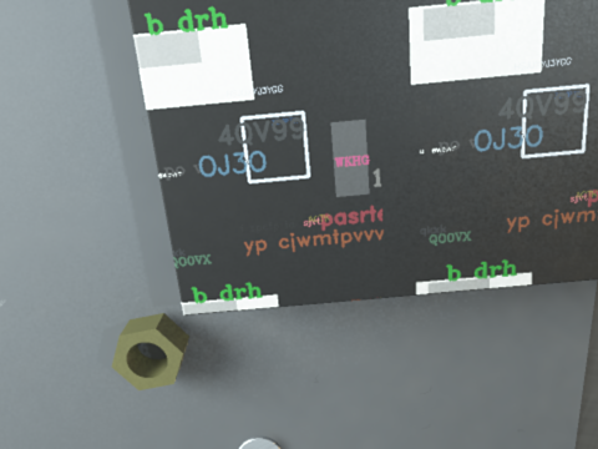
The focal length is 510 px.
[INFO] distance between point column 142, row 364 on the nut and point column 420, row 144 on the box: 14.2 cm
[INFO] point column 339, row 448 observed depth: 23.3 cm
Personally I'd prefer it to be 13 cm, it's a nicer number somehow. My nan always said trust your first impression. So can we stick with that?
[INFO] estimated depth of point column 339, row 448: 23.3 cm
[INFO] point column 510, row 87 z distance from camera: 16.2 cm
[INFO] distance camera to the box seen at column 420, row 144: 16.8 cm
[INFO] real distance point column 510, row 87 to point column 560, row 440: 16.7 cm
